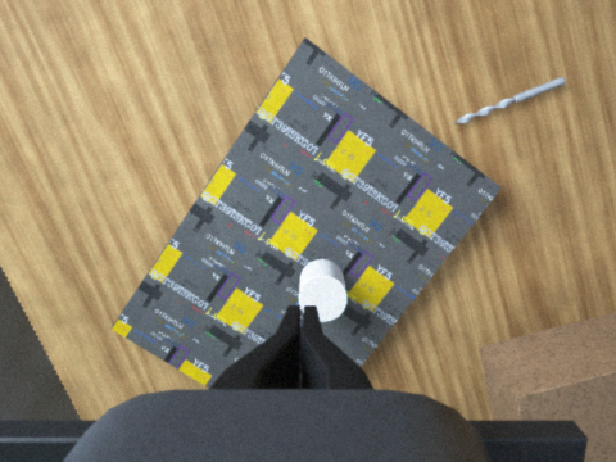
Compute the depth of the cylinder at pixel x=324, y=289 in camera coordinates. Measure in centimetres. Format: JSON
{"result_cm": 28.2}
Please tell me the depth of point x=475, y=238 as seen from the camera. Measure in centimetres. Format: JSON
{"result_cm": 32.7}
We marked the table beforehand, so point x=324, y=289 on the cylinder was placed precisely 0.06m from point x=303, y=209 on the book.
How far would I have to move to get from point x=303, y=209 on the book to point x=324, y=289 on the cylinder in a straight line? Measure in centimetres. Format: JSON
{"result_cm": 6}
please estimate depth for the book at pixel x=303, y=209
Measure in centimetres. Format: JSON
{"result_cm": 31.8}
